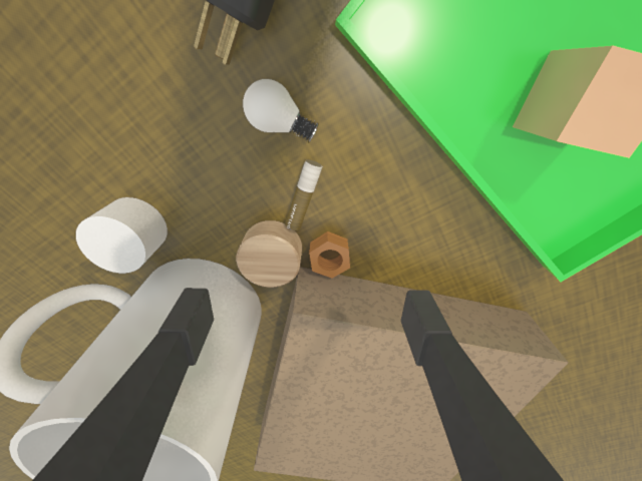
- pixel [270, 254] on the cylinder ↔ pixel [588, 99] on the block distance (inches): 7
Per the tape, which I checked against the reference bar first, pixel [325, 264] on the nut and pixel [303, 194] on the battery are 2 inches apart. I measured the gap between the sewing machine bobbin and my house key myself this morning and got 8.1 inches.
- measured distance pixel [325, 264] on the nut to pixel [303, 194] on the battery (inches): 2
